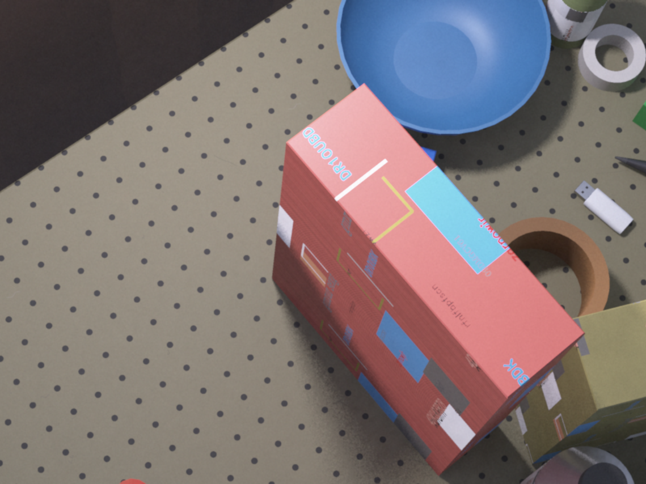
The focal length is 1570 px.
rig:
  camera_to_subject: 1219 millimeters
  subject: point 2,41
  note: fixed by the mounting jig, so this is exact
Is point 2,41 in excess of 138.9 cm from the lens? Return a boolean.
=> False
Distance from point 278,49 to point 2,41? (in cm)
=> 25.6 cm
